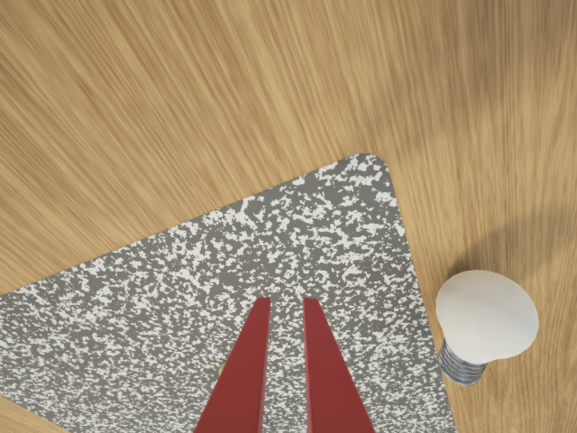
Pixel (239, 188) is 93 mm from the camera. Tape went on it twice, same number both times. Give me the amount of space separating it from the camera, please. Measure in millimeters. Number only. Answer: 93
